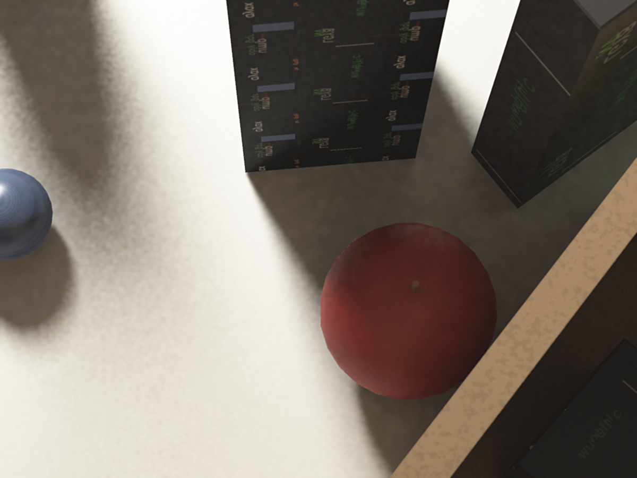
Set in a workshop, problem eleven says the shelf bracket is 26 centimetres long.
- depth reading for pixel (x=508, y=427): 63.5 centimetres
